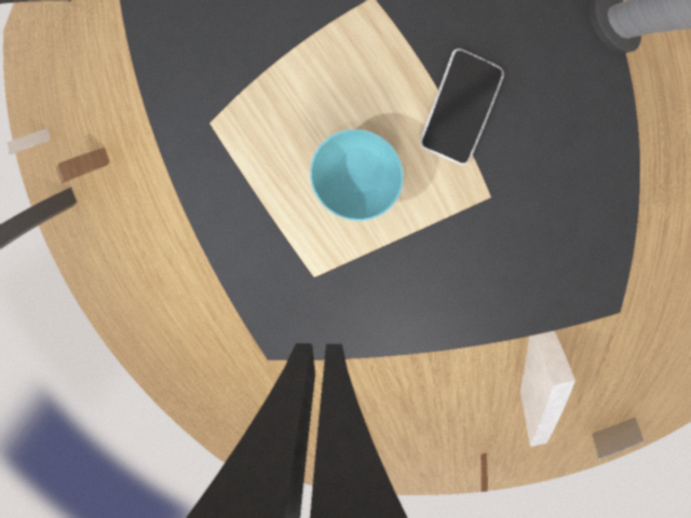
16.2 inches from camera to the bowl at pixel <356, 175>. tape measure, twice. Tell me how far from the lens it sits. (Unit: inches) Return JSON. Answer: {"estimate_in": 16.2}
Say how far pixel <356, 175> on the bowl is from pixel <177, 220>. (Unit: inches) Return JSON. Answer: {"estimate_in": 66.8}
